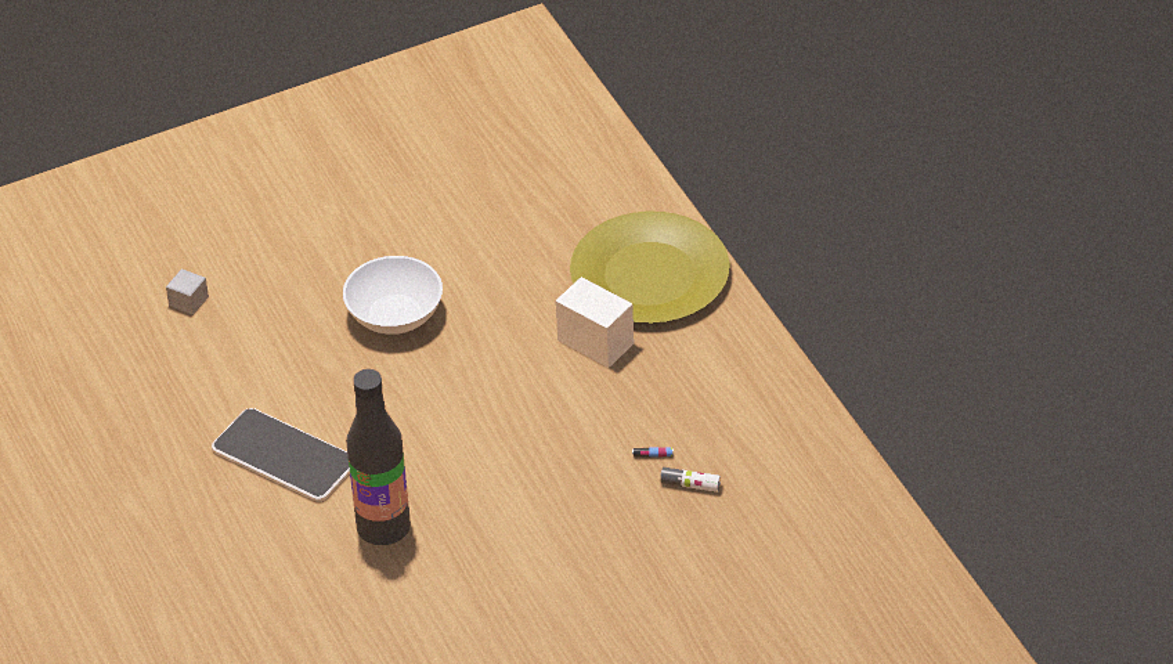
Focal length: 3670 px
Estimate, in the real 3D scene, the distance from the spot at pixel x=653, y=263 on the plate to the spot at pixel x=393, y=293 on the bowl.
Approximately 31 centimeters.
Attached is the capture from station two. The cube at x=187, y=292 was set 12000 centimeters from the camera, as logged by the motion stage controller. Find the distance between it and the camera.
That 12000 centimeters doesn't fit this picture. I'd estimate 425 centimeters.
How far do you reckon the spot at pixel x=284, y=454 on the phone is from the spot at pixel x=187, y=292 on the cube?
Approximately 27 centimeters.
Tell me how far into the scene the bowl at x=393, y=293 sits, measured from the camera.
Approximately 428 centimeters.
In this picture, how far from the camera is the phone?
Approximately 410 centimeters.
